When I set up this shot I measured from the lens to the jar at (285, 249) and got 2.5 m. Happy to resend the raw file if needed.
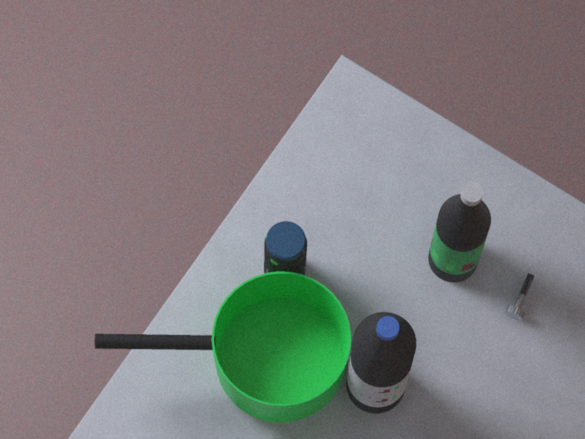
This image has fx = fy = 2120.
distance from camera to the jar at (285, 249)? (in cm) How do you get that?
Distance ≈ 250.0 cm (from the question)
So the depth is 250.0 cm.
